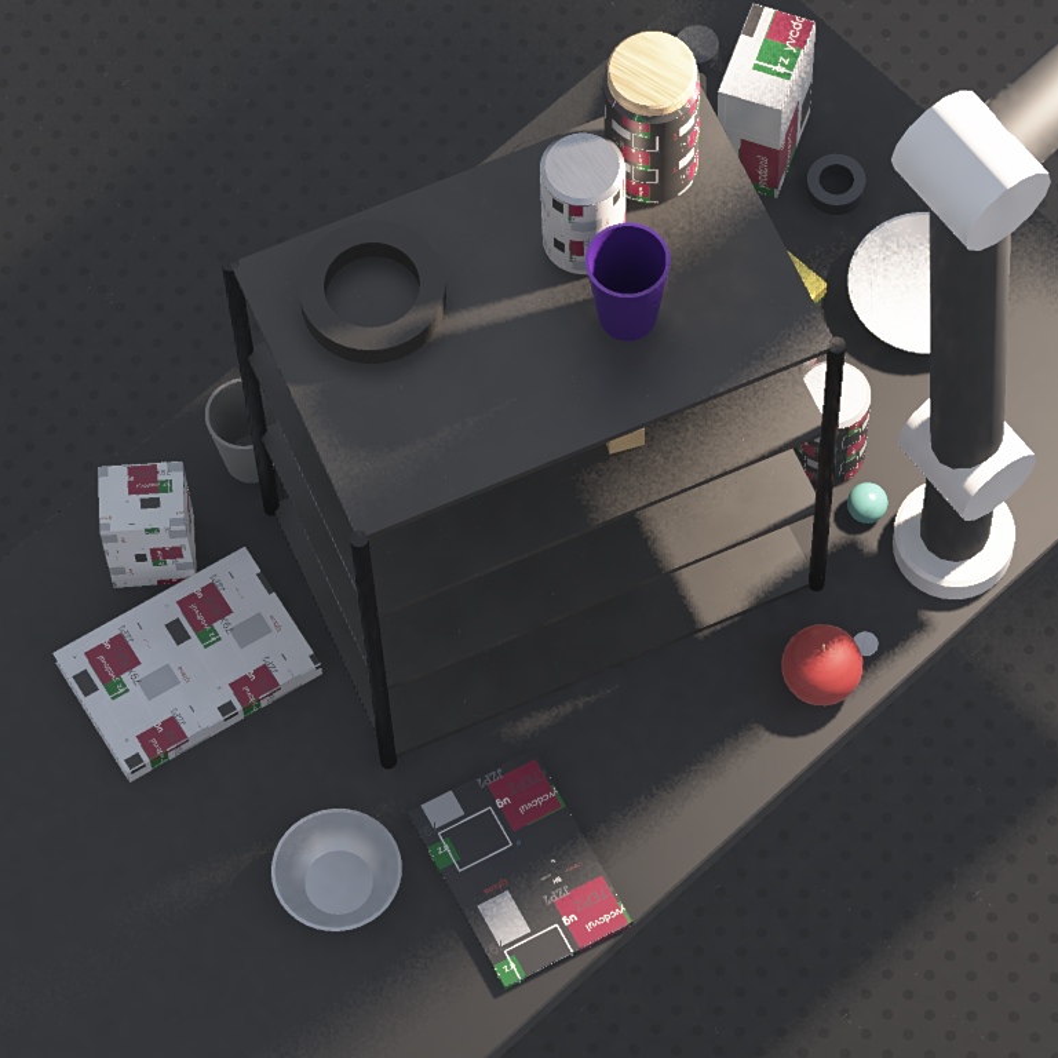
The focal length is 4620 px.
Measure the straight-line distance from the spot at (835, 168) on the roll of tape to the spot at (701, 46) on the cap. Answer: 17 cm
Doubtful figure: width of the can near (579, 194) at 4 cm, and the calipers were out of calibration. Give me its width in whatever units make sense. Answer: 6 cm
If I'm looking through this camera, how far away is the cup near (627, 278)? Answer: 365 cm
